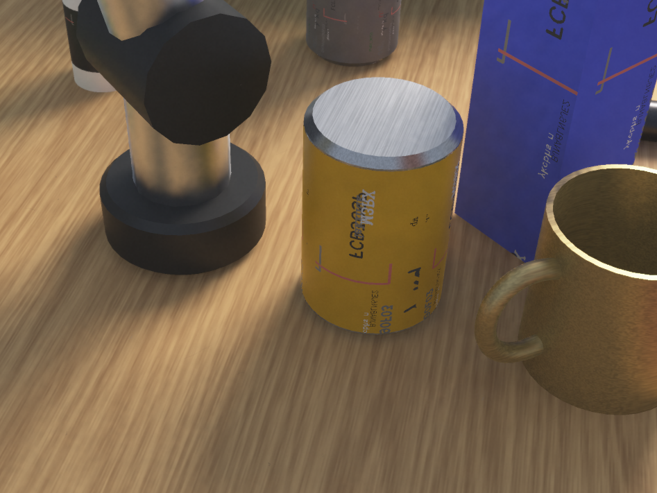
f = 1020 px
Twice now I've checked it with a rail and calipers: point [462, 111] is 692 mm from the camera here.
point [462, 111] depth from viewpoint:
692 mm.
